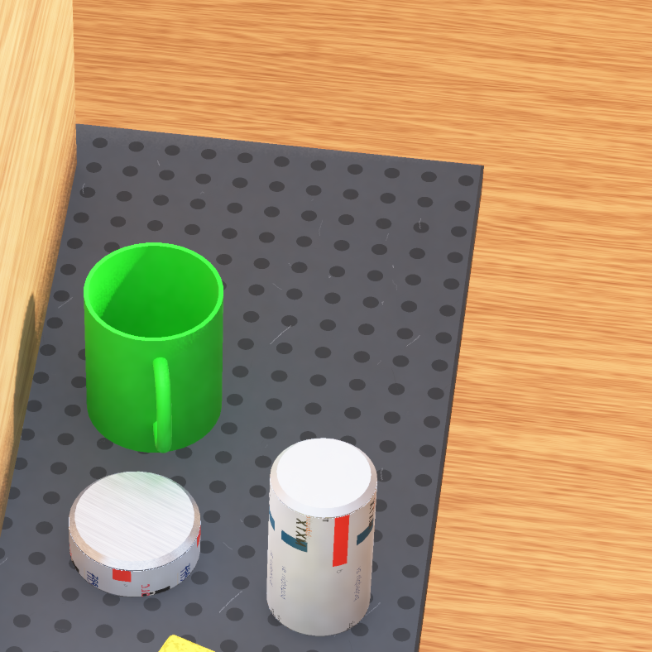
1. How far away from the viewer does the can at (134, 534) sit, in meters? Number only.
2.23
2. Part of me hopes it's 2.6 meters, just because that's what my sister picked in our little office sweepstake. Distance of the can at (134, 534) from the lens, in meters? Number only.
2.23
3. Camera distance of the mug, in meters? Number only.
2.26
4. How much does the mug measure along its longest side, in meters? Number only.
0.14
